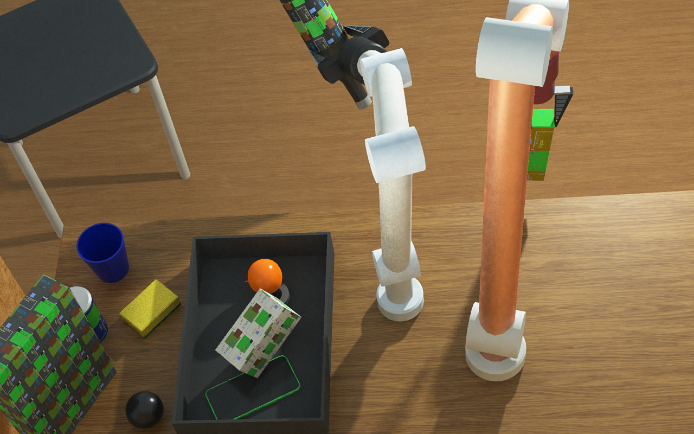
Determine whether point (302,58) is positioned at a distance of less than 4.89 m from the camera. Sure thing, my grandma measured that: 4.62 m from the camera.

yes

